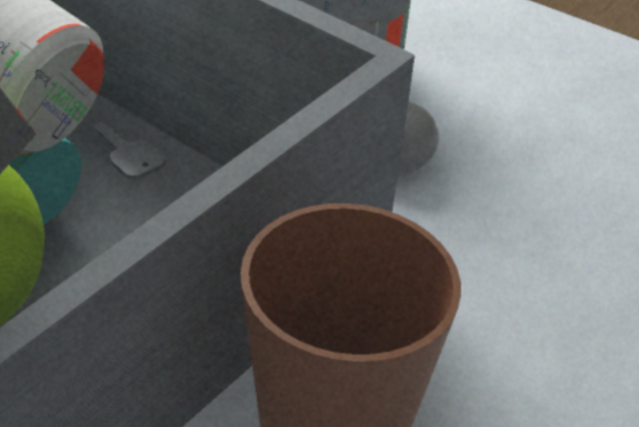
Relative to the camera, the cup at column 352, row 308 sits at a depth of 507 millimetres.
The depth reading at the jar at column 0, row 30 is 515 millimetres.
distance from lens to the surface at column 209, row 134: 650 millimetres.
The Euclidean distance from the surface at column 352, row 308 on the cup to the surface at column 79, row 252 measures 165 millimetres.
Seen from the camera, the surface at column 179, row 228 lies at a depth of 448 millimetres.
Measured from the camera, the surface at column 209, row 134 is 650 millimetres away.
